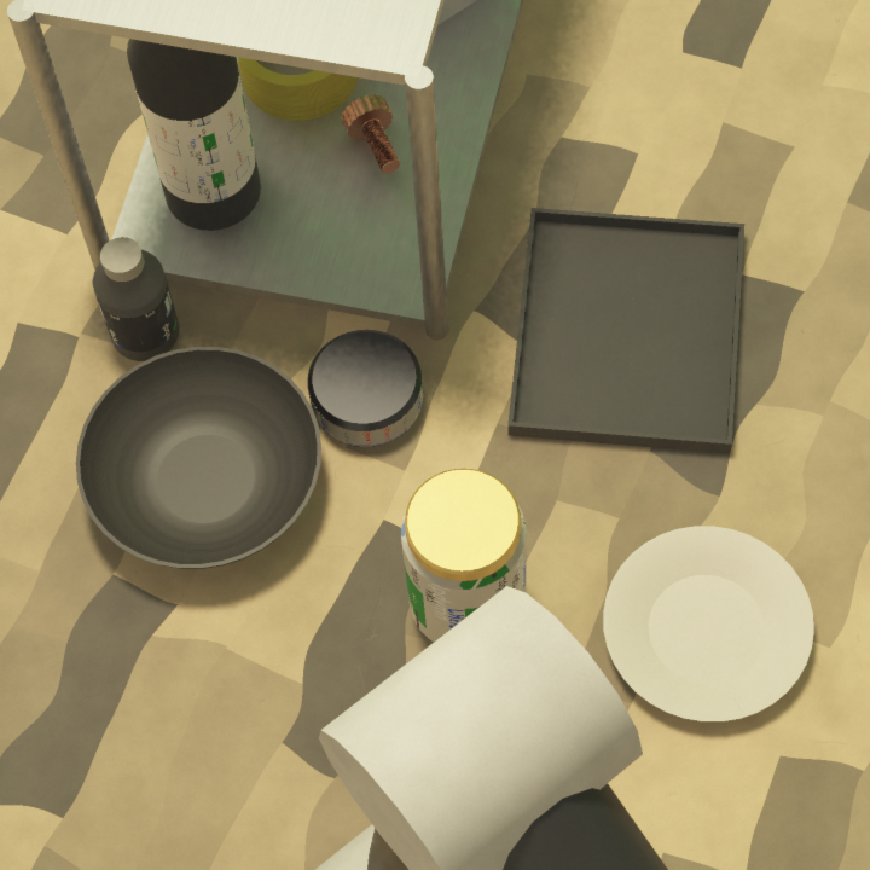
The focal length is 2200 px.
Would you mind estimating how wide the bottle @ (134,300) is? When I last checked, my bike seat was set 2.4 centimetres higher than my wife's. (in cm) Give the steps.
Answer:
Distance from the camera ~ 161.7 cm
Edges: (100, 309), (169, 286)
Span in the image = sqrt((169 - 100)**2 + (309 - 286)**2) = 73 px
Physical span = distance from the camera * span in the image / focal length = 161.7 * 73 / 2200 = 5.4 cm
